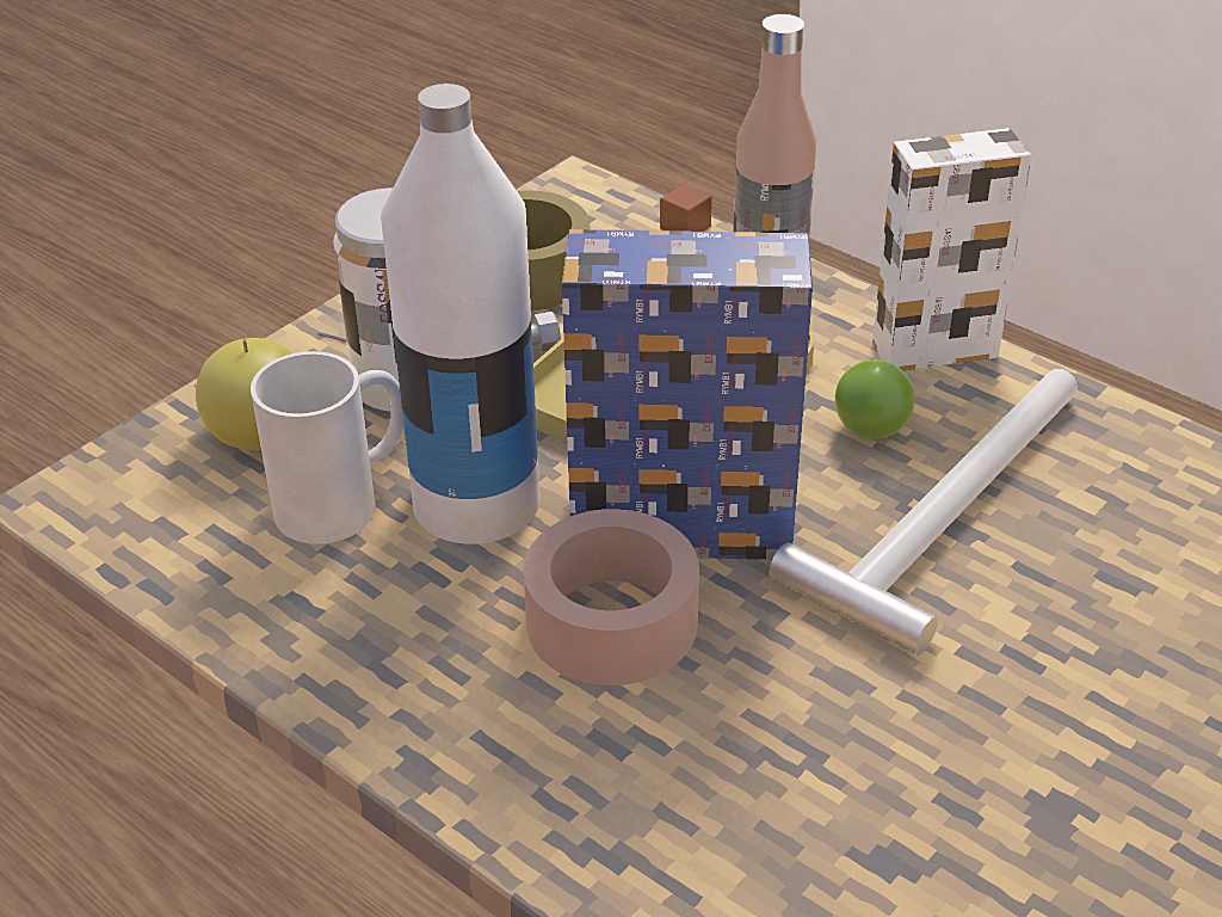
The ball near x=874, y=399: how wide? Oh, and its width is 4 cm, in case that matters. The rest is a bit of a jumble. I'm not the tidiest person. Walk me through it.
Real size: about 4.0 cm, as given
So the width is 4.0 cm.
